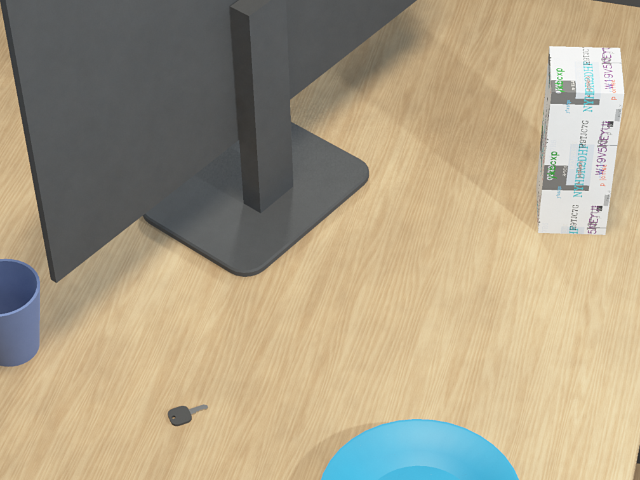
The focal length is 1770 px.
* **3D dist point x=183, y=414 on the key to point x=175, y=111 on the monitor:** 0.3 metres.
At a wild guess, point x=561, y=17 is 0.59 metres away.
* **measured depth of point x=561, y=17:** 2.18 metres.
